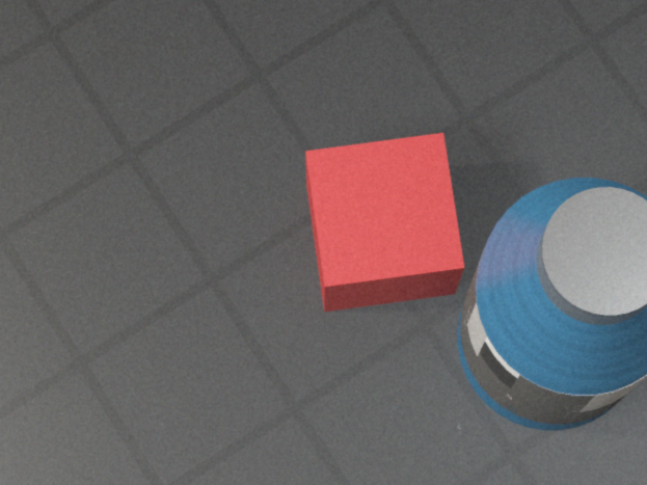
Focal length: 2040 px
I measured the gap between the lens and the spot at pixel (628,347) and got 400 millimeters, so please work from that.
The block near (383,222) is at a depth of 453 millimeters.
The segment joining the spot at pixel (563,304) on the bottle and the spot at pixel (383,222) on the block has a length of 76 millimeters.
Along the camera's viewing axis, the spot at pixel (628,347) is 400 millimeters out.
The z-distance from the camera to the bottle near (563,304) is 386 millimeters.
